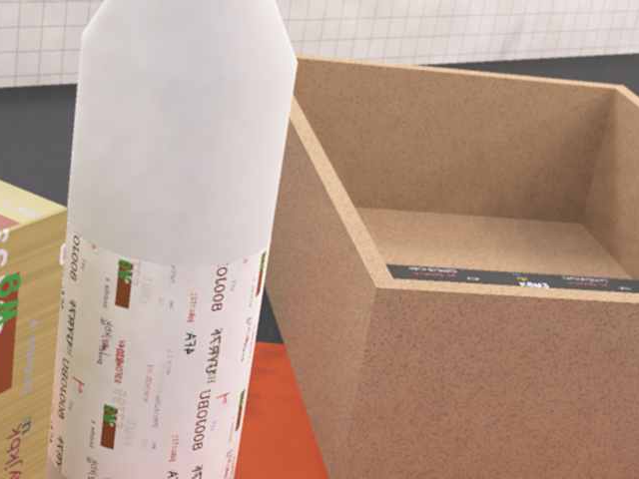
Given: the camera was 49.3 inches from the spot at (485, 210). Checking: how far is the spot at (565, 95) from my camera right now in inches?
roughly 47.9 inches
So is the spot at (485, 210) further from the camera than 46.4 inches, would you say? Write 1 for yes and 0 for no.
1
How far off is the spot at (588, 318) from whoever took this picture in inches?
roughly 30.1 inches
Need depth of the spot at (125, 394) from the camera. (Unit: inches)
roughly 25.2 inches
